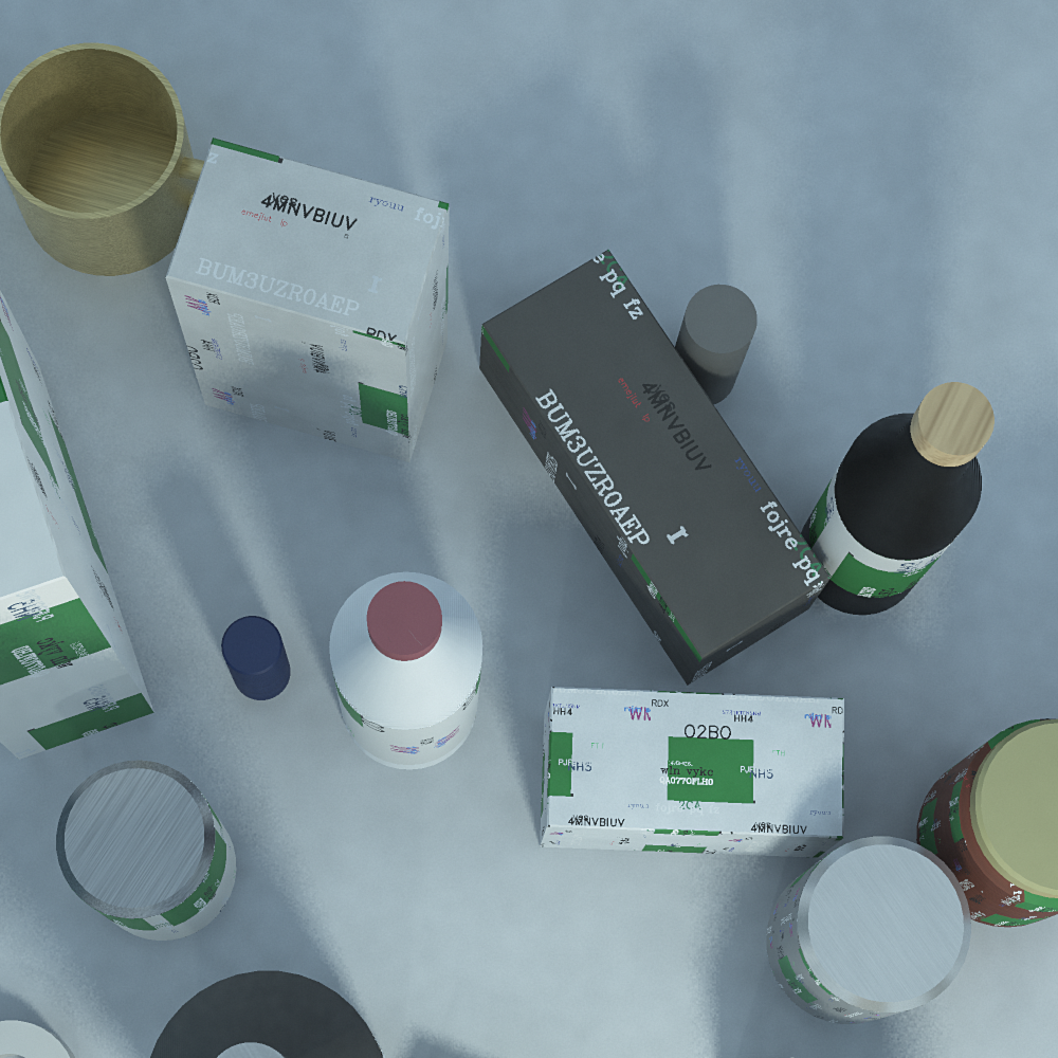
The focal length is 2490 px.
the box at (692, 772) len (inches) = 5
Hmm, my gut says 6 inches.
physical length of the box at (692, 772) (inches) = 5
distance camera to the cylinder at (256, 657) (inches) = 44
